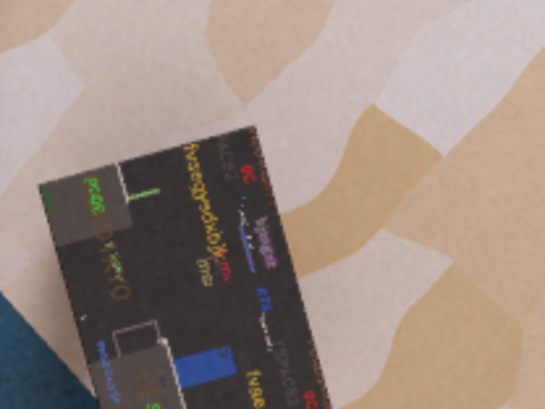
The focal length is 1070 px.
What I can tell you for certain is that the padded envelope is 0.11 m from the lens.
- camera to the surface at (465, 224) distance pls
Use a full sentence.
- The camera sees the surface at (465, 224) at a depth of 0.458 m.
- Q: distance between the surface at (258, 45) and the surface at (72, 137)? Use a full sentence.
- Measured point to point, the surface at (258, 45) and the surface at (72, 137) are 0.087 m apart.
